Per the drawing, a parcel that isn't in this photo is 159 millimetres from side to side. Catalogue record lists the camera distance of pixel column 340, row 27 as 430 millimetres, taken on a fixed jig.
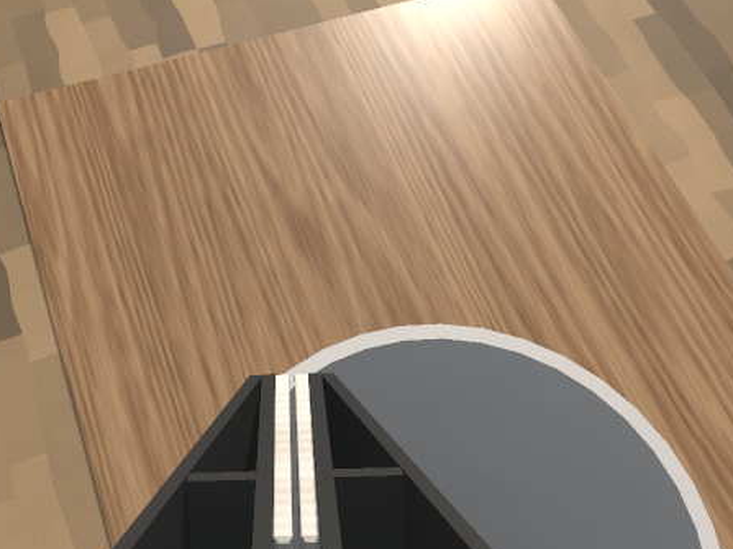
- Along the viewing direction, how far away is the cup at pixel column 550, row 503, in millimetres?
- The depth of the cup at pixel column 550, row 503 is 254 millimetres.
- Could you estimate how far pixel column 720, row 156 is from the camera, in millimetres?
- Along the camera's viewing axis, pixel column 720, row 156 is 414 millimetres out.
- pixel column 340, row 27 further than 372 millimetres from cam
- Yep.
